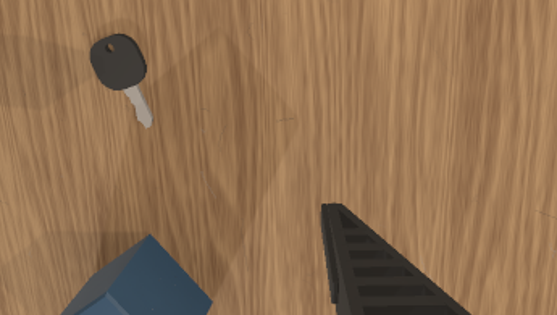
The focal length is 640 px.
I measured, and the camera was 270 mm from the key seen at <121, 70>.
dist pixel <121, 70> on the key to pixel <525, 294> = 194 mm
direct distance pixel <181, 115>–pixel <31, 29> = 76 mm
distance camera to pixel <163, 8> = 256 mm
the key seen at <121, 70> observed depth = 270 mm
